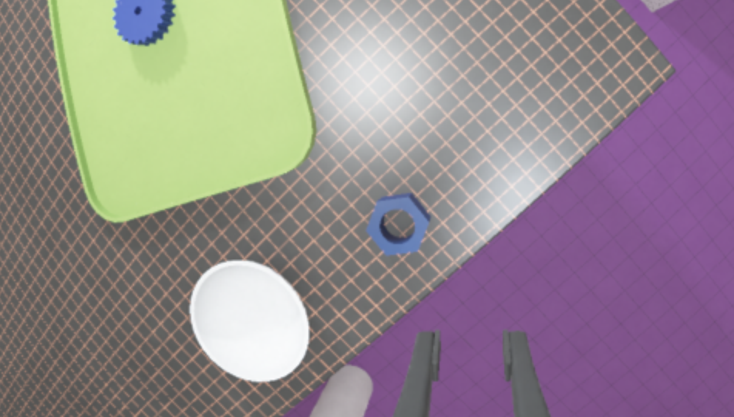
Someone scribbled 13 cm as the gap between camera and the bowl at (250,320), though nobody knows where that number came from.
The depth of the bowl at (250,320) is 43.2 cm.
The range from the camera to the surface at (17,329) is 49.9 cm.
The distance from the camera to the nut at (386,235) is 38.9 cm.
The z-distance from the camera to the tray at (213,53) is 39.9 cm.
